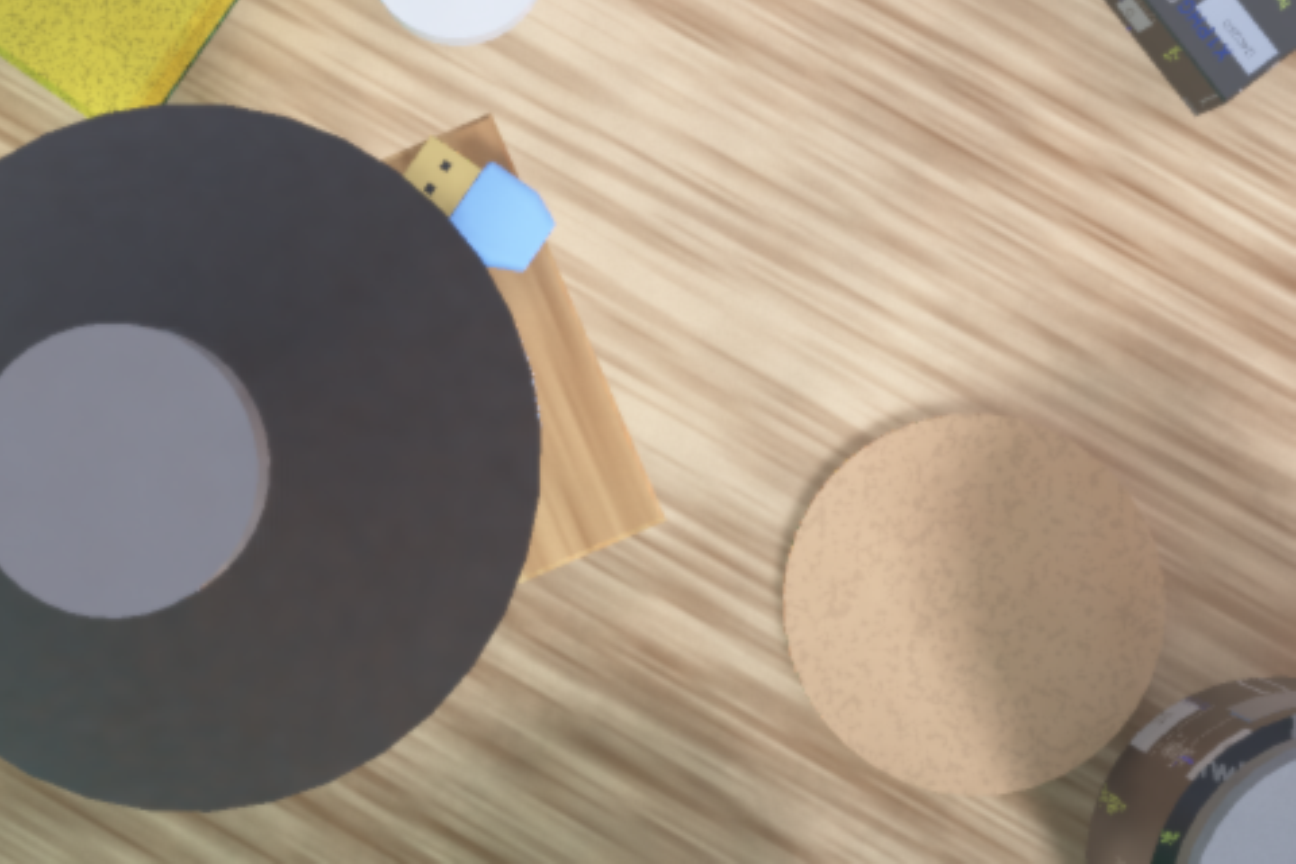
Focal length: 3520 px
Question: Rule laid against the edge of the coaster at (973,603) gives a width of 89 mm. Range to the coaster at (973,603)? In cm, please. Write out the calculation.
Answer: Real span = 8.9 cm (your figure)
Opposite edges: (802, 518), (1142, 688)
Apparent span = sqrt((1142 - 802)**2 + (688 - 518)**2) = 380 px
Depth = focal length * real span / apparent span = 3520 * 8.9 / 380 = 82.4 cm
